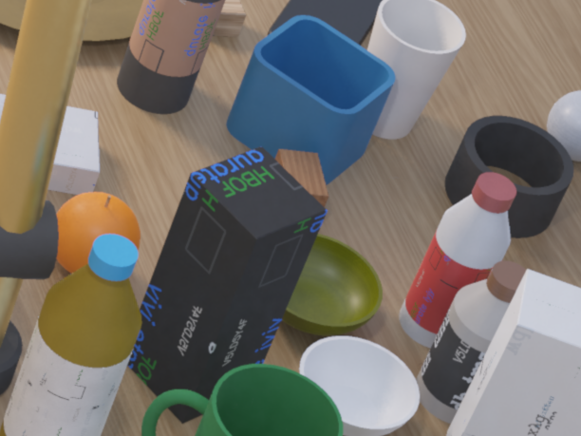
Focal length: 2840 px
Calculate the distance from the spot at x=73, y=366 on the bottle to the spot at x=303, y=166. 0.4 m
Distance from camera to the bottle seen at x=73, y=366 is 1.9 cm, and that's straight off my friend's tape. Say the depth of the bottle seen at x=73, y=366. That 1.9 cm doesn't fit this picture. I'd estimate 1.85 m.
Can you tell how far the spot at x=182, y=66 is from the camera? 2.21 m
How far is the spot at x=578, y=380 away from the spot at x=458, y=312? 0.13 m
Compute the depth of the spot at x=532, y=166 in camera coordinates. 2.31 m
